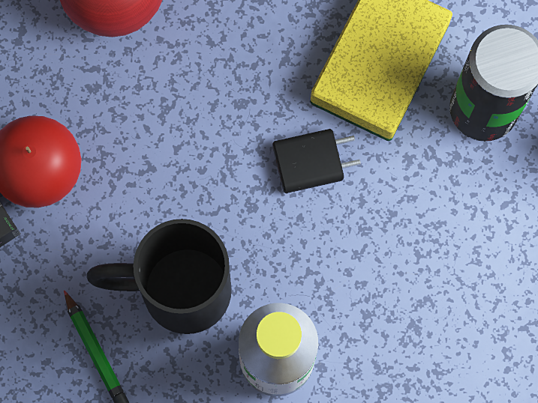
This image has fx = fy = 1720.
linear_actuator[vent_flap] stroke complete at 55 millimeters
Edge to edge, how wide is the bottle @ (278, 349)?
53 millimeters
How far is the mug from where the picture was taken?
1293 millimeters
